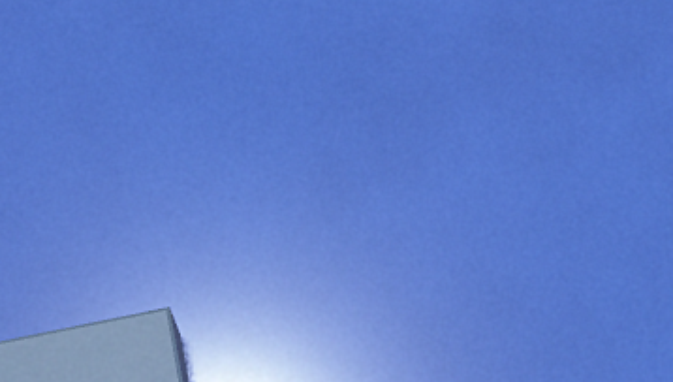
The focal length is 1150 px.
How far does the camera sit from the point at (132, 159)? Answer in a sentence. The point at (132, 159) sits about 28.3 cm away.
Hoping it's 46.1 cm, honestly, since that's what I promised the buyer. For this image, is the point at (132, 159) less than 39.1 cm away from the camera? Yep.
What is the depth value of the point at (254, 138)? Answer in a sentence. It's about 28.6 cm away.
